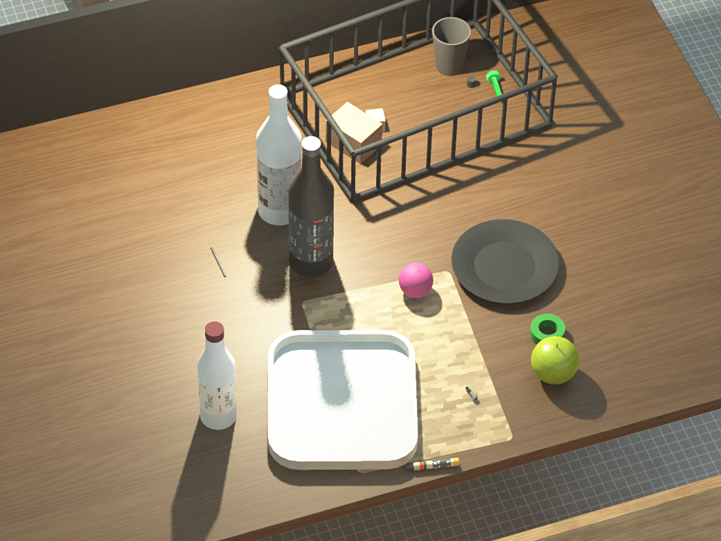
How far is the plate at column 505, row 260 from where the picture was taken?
I'd say 4.48 m.

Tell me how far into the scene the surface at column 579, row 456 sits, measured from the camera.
About 5.1 m from the camera.

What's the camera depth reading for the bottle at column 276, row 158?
I'd say 4.4 m.

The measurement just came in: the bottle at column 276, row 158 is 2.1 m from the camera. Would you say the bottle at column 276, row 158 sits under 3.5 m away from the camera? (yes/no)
yes

